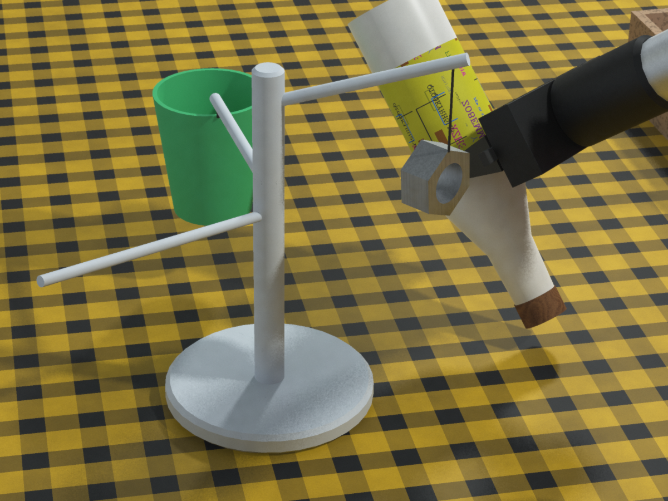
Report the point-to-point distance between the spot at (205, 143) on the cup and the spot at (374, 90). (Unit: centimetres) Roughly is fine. 39 cm
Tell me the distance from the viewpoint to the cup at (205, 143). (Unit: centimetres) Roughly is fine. 114 cm
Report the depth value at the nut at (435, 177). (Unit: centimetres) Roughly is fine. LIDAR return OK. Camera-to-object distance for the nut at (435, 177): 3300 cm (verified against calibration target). About 99 cm, going by the photo. Is 3300 cm a typo?
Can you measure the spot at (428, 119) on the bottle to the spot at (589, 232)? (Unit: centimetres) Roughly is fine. 23 cm
